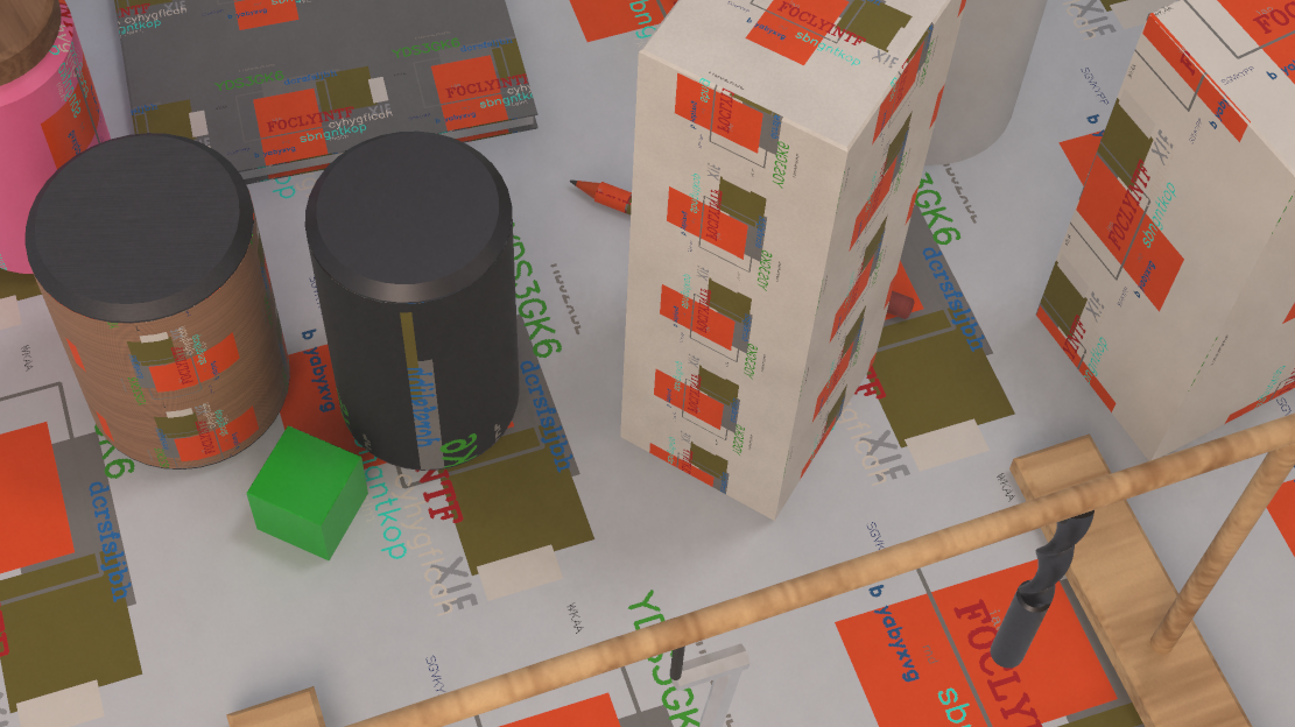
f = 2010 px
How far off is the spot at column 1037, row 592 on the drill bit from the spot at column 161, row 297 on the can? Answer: 28.1 cm
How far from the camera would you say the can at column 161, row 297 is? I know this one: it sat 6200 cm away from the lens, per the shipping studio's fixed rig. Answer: It looks closer to 63.4 cm, so I'd double-check that 6200 cm.
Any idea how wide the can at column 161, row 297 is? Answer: 7.2 cm
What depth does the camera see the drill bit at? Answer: 57.5 cm
